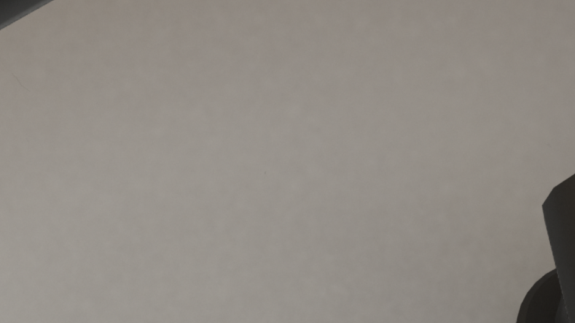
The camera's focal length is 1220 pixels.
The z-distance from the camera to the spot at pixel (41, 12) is 79.5 centimeters.
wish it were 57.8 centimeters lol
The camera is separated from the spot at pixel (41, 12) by 79.5 centimeters.
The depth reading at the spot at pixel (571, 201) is 55.2 centimeters.
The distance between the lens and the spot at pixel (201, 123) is 73.9 centimeters.
